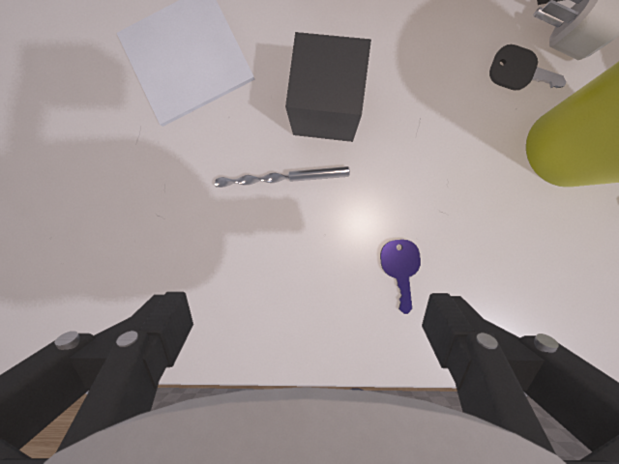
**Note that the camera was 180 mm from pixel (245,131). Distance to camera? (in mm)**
180 mm

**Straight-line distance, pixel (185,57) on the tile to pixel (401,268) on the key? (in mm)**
193 mm

